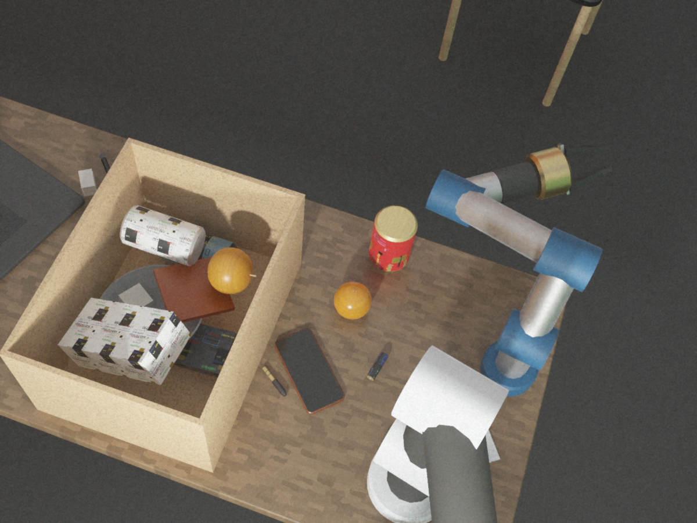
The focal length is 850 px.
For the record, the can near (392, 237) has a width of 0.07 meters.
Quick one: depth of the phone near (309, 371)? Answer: 1.4 meters.
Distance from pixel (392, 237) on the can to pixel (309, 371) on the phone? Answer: 0.26 meters.
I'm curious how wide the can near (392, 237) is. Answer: 0.07 meters.
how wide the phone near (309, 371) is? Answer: 0.07 meters.
